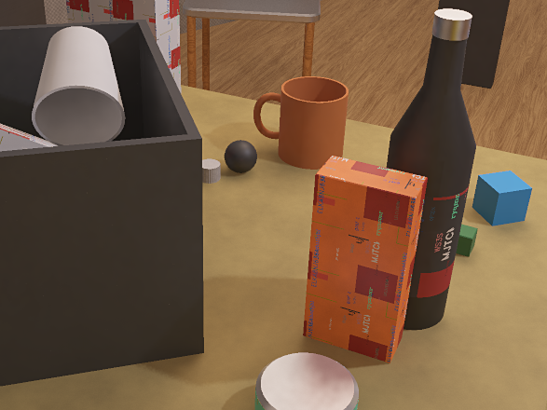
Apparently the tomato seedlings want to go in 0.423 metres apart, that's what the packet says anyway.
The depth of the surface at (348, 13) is 3.996 metres.
